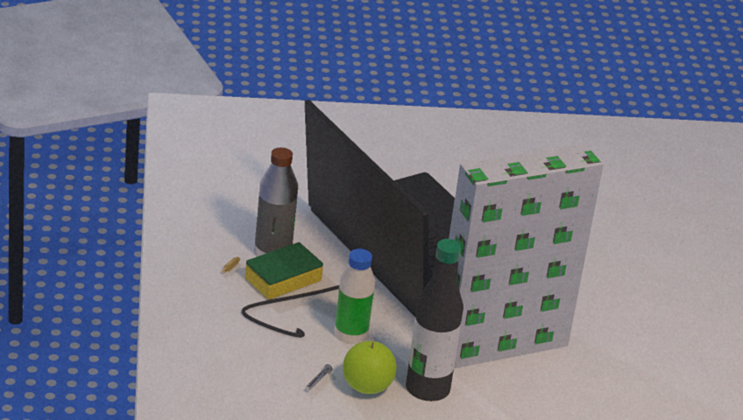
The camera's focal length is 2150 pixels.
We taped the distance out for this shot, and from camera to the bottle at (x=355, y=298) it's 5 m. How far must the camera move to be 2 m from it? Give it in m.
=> 3 m
